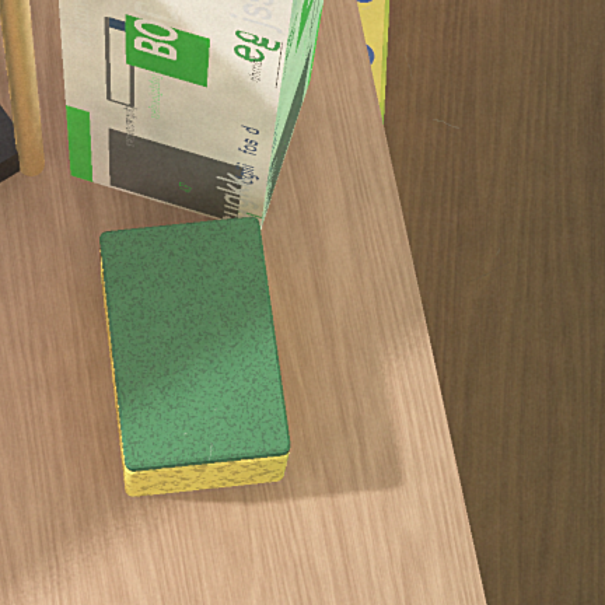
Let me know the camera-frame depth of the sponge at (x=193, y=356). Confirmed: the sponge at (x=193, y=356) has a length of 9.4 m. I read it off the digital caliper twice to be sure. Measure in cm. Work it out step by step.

9.4 m can't be right, so I'll go by the picture.
True size ~ 9.4 cm
Edge pixels: (180, 224), (210, 488)
Apparent size = sqrt((210 - 180)**2 + (488 - 224)**2) = 266 px
Focal length ~ 2170 px
Depth = focal length * true size / apparent size = 2170 * 9.4 / 266 = 76.7 cm
